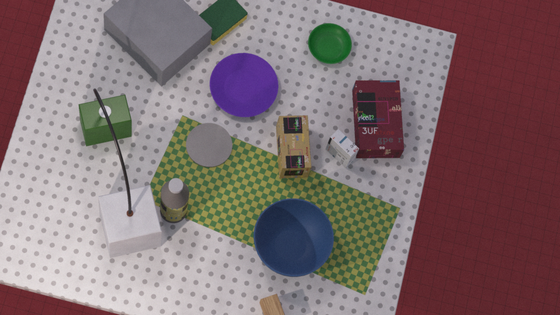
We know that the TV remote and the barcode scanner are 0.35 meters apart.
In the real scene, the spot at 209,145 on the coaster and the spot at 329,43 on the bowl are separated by 0.38 meters, point to point.
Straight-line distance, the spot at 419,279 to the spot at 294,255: 0.93 meters.
